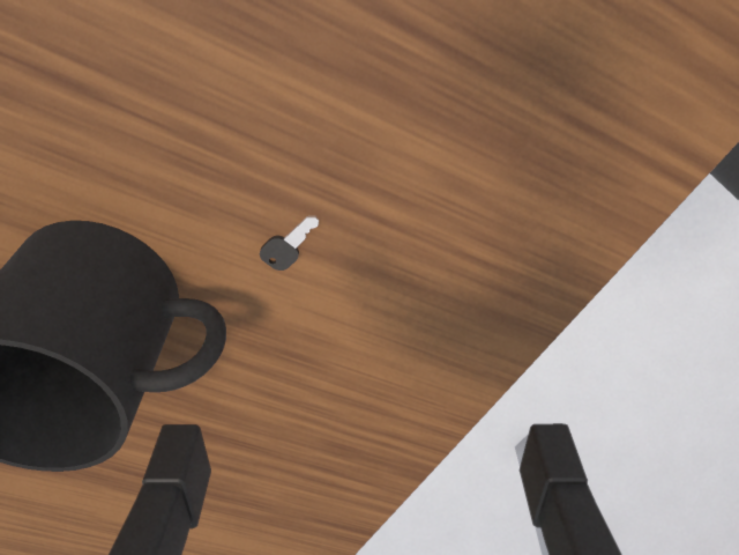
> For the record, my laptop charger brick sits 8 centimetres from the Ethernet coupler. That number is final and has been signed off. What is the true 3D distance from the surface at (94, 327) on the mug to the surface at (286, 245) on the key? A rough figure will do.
10 centimetres
